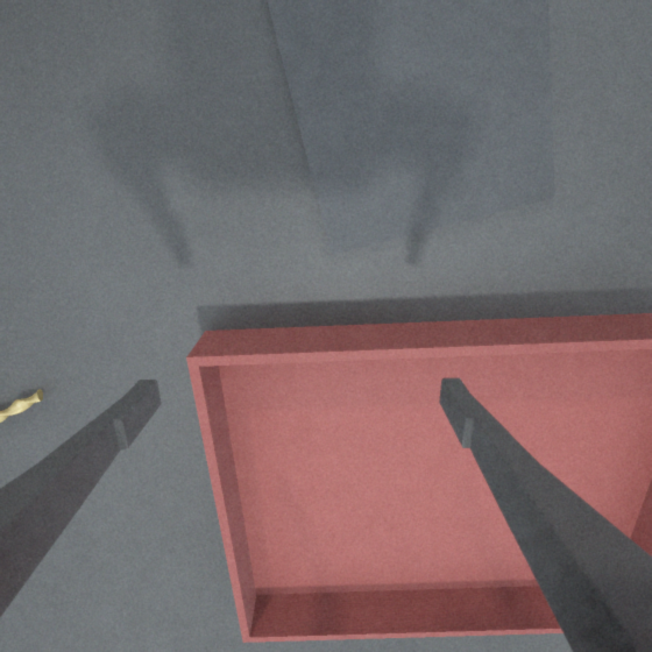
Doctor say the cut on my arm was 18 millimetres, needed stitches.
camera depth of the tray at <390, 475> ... 245 millimetres.
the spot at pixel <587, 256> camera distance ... 195 millimetres.
